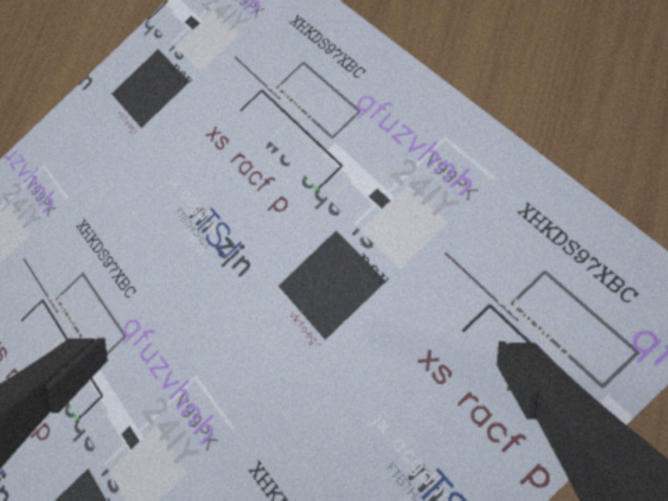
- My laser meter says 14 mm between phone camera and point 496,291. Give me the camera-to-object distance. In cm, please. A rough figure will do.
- 14 mm can't be right. It looks like about 14 cm.
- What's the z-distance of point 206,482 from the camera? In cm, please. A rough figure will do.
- 15 cm
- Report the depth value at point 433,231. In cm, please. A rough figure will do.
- 15 cm
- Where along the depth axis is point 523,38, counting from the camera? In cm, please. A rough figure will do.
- 16 cm
